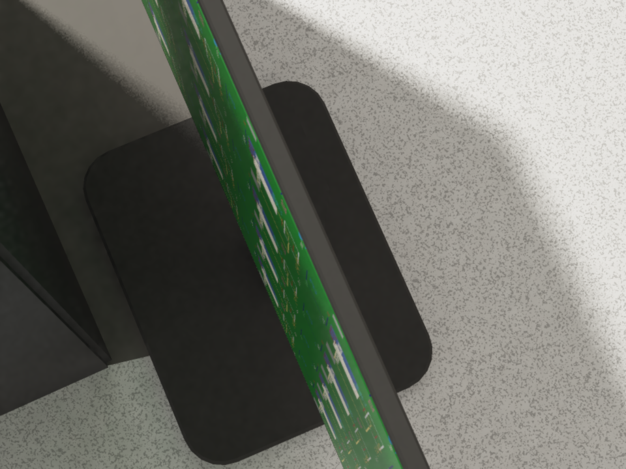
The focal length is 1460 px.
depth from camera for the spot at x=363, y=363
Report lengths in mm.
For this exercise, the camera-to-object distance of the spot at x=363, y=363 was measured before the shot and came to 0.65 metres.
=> 650 millimetres.
